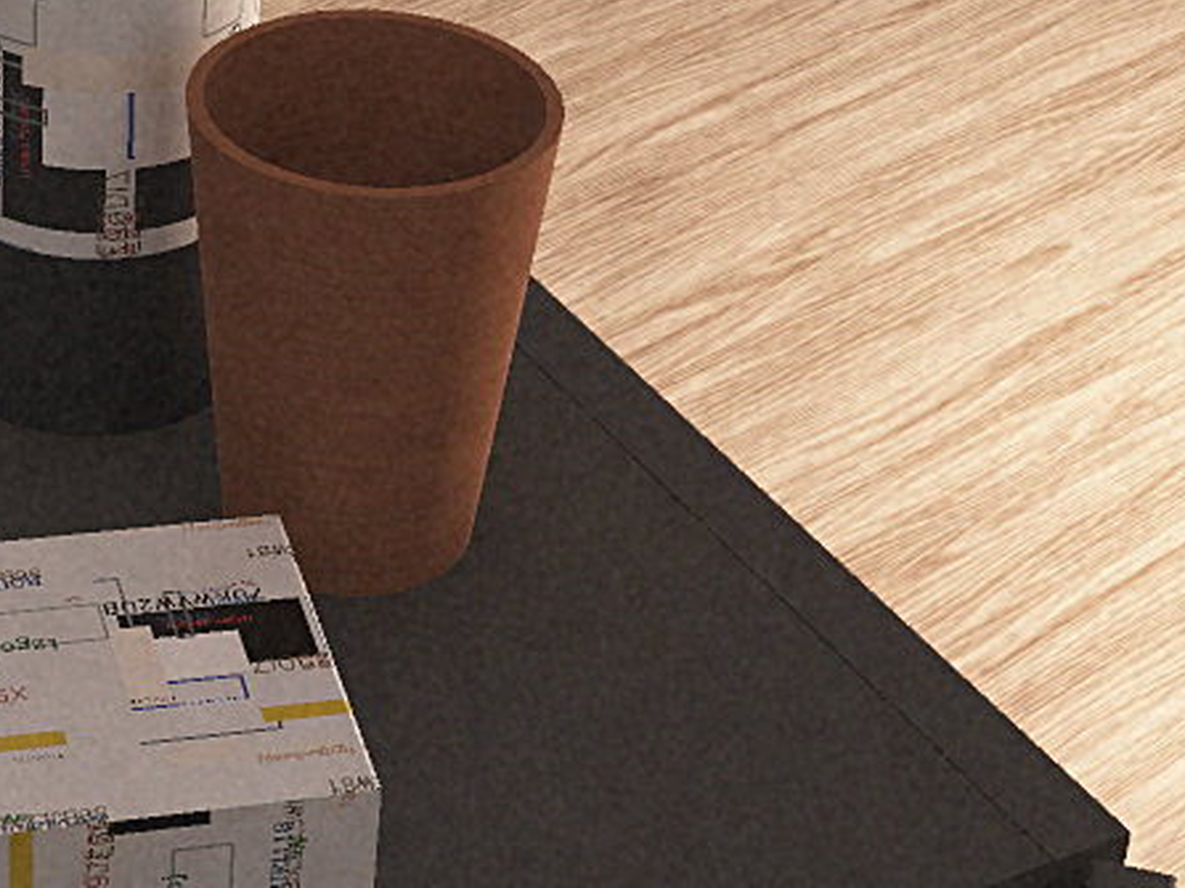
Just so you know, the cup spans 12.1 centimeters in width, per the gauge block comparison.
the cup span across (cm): 12.1
